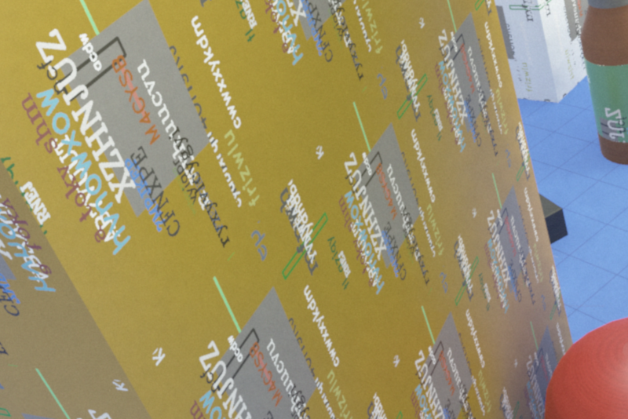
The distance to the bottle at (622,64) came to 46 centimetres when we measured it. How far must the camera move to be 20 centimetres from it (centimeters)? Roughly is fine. 26 centimetres
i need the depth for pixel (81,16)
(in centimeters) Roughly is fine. 15 centimetres
